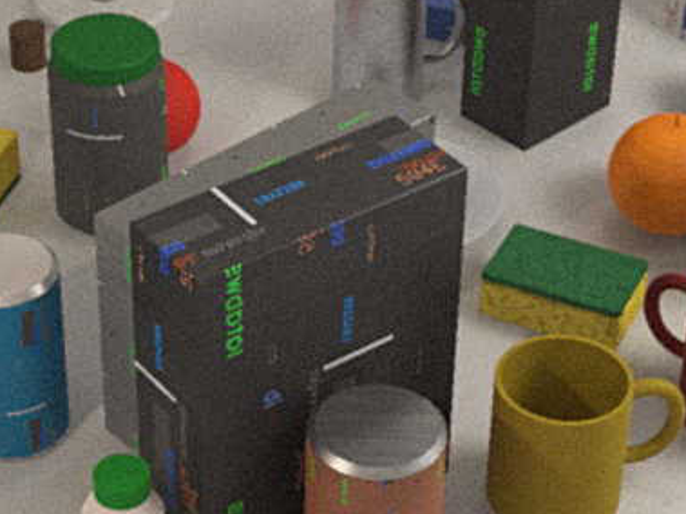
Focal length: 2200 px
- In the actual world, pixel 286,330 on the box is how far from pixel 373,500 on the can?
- ~9.9 centimeters
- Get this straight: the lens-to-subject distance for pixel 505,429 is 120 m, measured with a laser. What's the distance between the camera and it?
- Roughly 122.3 centimeters. The 120 m figure must have the wrong number or unit.
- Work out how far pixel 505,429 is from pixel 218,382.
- ~18.7 centimeters
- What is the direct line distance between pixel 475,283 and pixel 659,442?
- ~21.2 centimeters
